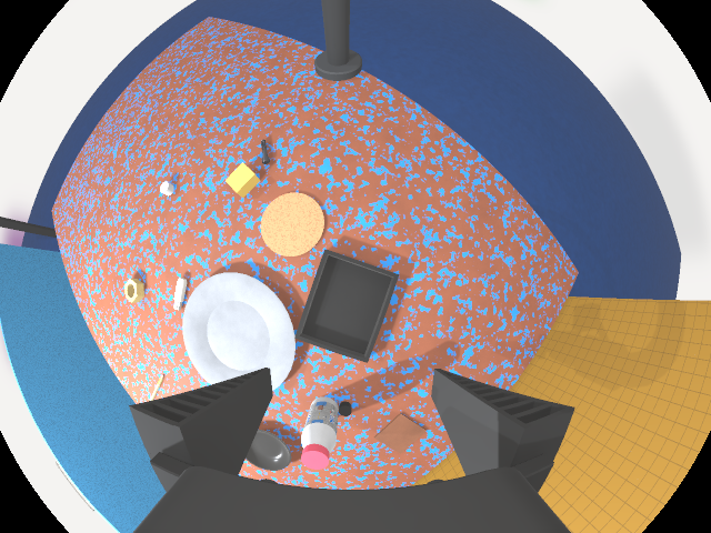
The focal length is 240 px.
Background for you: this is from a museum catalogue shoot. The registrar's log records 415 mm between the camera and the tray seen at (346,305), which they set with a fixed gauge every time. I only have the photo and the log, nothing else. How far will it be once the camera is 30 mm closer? 385 mm
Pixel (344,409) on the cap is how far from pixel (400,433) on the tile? 132 mm
